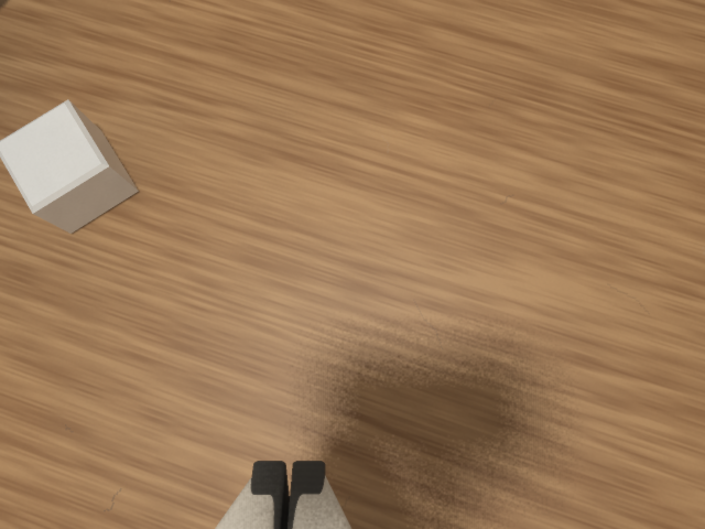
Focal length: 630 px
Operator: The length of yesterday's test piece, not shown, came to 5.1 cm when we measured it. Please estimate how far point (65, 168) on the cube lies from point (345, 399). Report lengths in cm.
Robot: 11.7
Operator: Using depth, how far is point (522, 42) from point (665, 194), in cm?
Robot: 7.5
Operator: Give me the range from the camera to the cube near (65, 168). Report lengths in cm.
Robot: 19.8
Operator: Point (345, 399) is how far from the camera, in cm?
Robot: 20.8
